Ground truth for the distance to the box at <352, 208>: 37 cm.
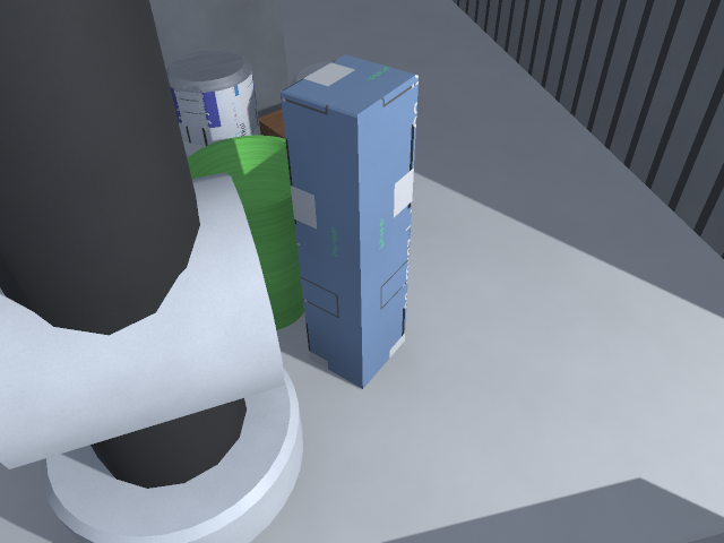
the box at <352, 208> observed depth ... 37 cm
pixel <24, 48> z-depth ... 18.8 cm
